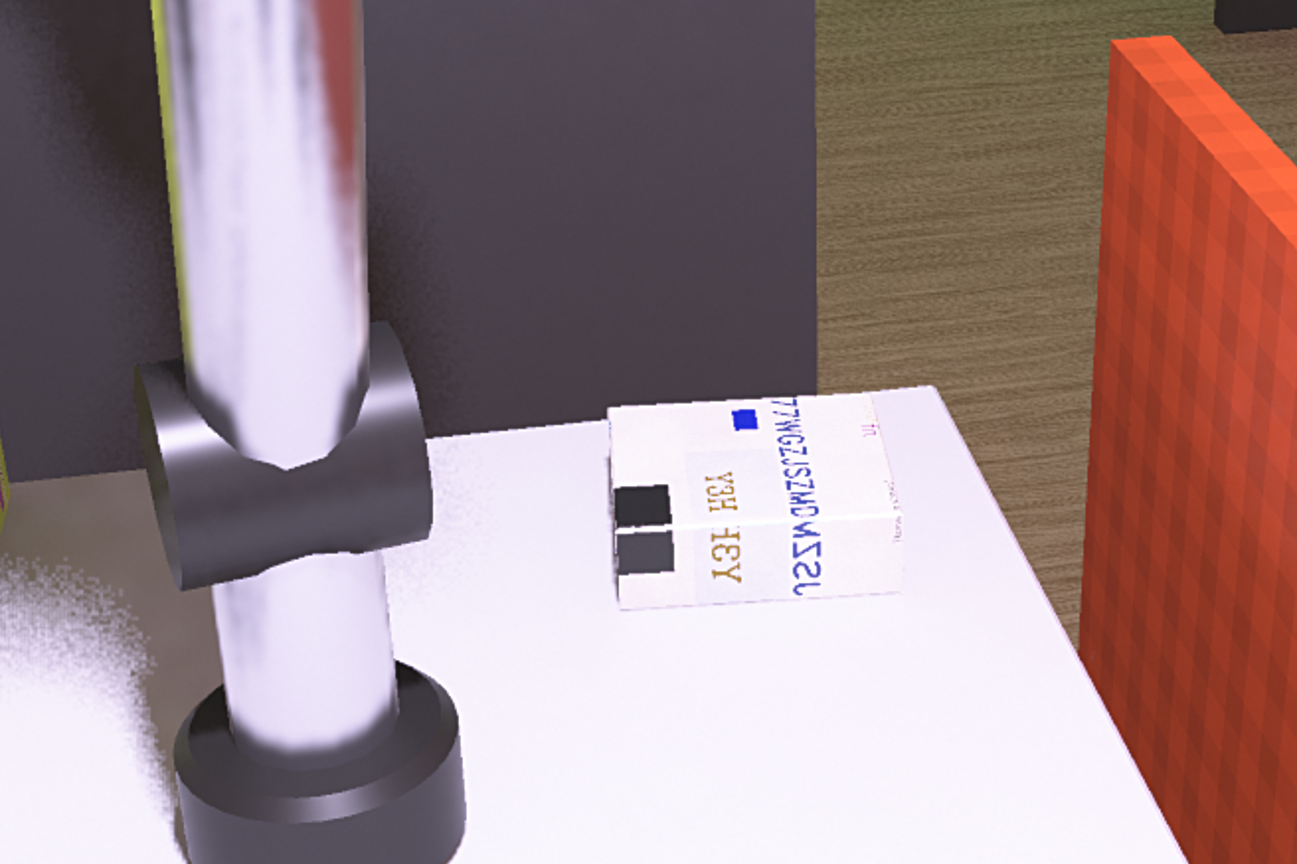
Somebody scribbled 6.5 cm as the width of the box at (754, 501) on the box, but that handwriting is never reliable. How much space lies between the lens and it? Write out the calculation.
True size ≈ 8.1 cm
Edge pixels: (613, 509), (897, 491)
Size in the image = √((897 − 613)² + (509 − 491)²) = 285 px
Focal length ≈ 2490 px
Distance = focal length × true size ÷ size in the image = 2490 × 8.1 ÷ 285 = 70.8 cm
